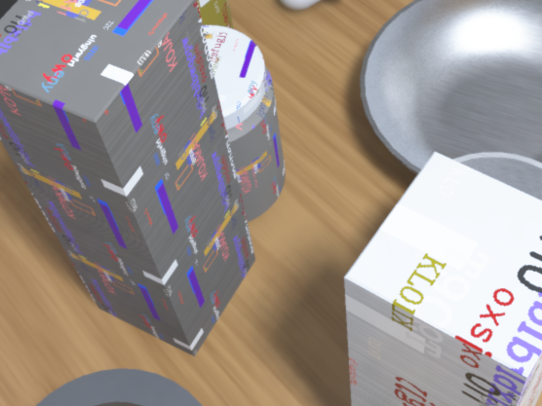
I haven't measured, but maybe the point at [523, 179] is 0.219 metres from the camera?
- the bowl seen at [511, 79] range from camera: 0.578 metres
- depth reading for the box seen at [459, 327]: 0.282 metres
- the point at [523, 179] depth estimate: 0.443 metres
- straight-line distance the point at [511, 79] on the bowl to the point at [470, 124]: 0.046 metres
